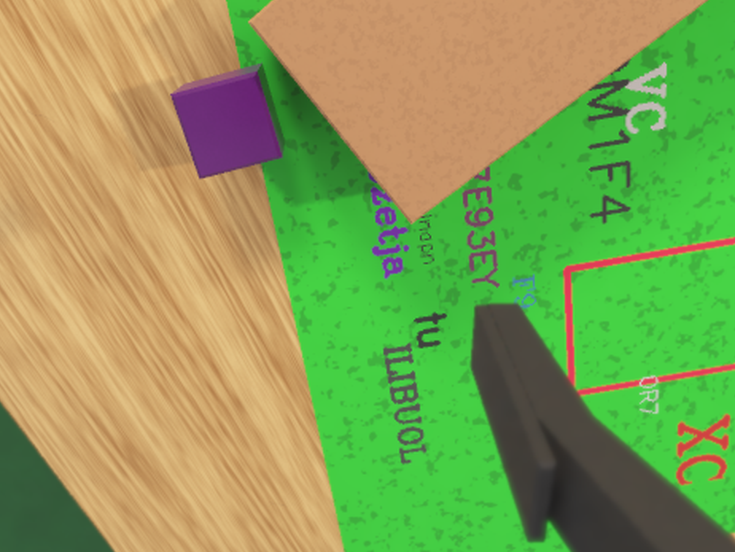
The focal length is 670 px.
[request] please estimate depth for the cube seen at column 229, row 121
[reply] approx. 20.2 cm
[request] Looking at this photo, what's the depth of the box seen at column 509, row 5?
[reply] approx. 18.2 cm
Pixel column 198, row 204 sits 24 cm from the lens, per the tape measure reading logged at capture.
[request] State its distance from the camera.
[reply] 24 cm
